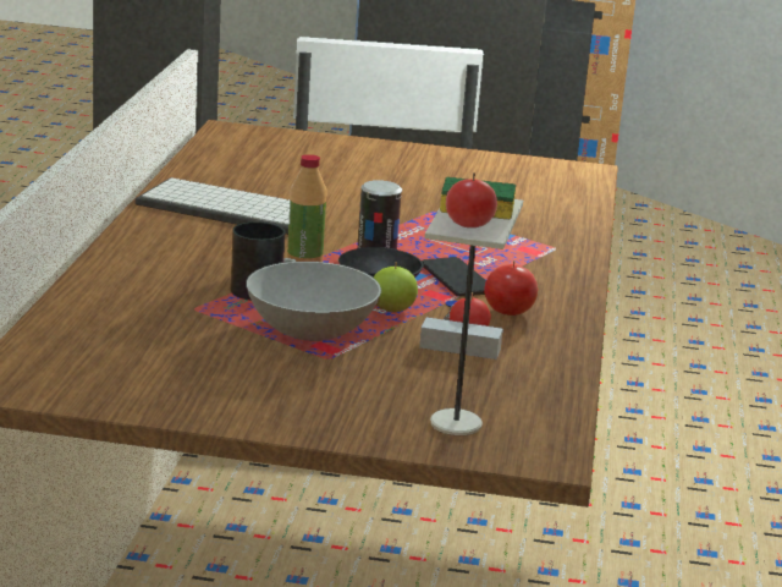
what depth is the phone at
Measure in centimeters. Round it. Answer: About 263 cm.
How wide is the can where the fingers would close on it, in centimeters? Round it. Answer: About 6 cm.
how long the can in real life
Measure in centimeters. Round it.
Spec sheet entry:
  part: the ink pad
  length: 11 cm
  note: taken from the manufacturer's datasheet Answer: About 10 cm.
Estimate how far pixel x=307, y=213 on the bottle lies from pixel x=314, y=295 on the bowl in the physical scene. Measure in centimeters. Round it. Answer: About 19 cm.
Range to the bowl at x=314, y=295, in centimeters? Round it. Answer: About 247 cm.
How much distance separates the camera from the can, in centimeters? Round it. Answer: About 265 cm.
